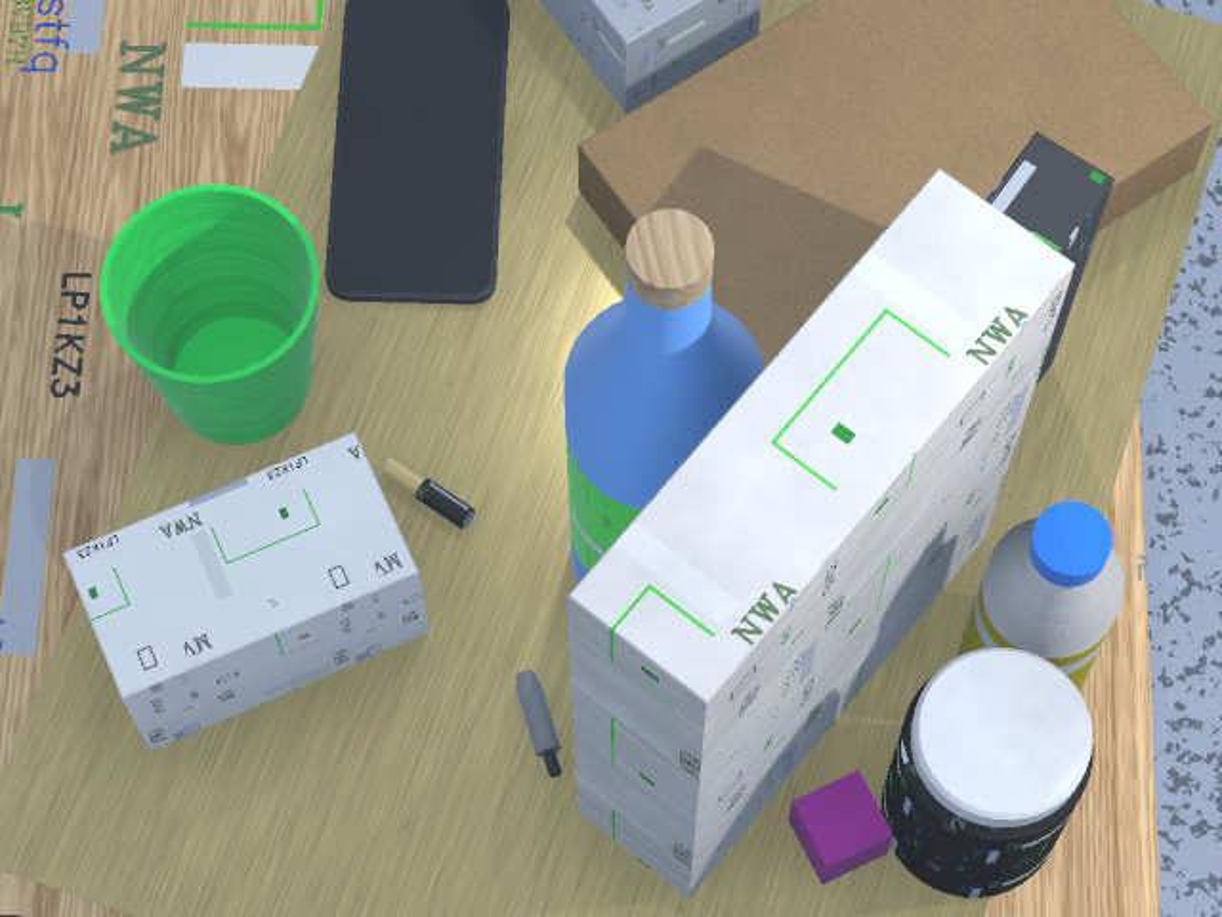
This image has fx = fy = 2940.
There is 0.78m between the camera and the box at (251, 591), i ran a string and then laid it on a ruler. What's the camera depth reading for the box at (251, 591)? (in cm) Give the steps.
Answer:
Depth = 78.0 cm (your figure)
There's nothing to calculate: the depth is 78.0 cm.
